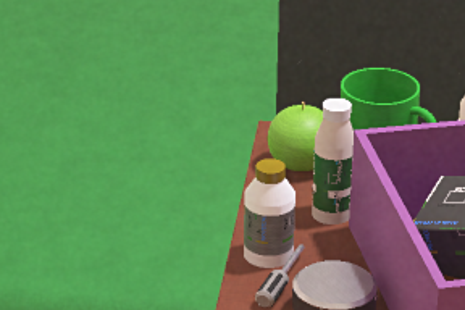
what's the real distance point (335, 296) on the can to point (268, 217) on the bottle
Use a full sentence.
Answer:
The segment joining point (335, 296) on the can and point (268, 217) on the bottle has a length of 0.4 ft.
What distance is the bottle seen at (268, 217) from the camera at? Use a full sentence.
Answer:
The camera is separated from the bottle seen at (268, 217) by 5.9 ft.
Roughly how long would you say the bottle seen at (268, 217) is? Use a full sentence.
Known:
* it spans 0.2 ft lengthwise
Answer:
The overall length of the bottle seen at (268, 217) works out to 0.2 ft.
